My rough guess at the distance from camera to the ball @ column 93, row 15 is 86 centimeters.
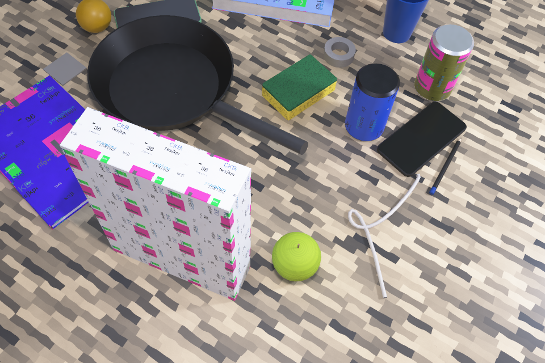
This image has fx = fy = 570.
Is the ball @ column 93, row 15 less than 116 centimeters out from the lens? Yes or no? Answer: yes
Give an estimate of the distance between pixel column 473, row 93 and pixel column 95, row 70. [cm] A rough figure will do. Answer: 65
